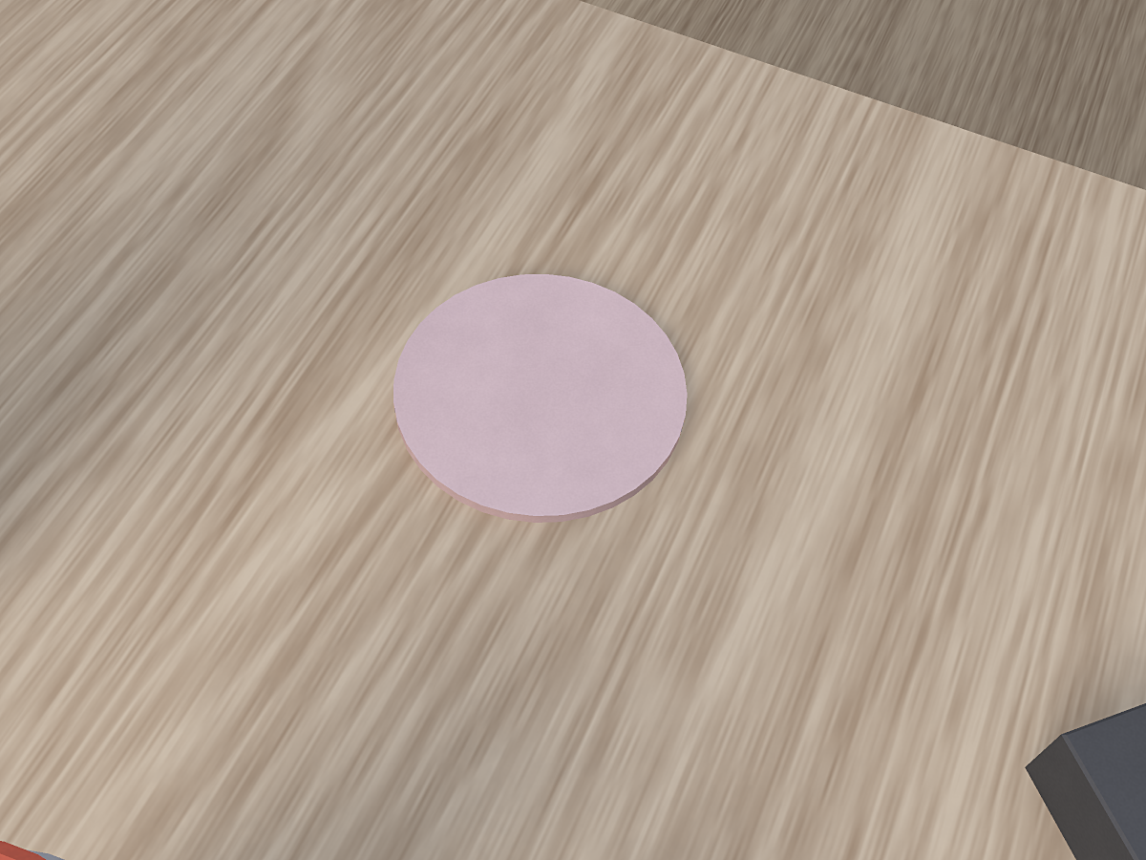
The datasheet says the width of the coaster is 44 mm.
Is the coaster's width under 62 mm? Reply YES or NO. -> YES.
